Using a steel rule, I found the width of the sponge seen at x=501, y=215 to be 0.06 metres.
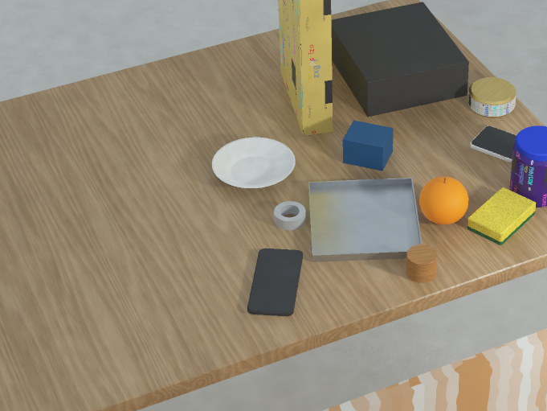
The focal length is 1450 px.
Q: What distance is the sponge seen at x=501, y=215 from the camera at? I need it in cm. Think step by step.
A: True size = 6.0 cm (given)
Edges: (487, 200), (516, 231)
Apparent size = √((516 - 487)² + (231 - 200)²) = 42 px
Distance = focal length · true size / apparent size = 1450 · 6.0 / 42 = 207.1 cm
